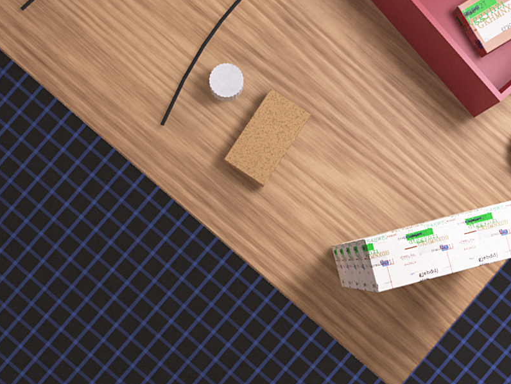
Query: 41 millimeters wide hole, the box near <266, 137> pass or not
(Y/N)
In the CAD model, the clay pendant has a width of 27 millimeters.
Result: N
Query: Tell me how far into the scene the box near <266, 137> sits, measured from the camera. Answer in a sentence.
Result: The box near <266, 137> sits 1202 millimeters from the camera.
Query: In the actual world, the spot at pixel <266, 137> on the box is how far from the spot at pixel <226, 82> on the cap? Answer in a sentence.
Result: The vector from the spot at pixel <266, 137> on the box to the spot at pixel <226, 82> on the cap has a length of 91 millimeters.
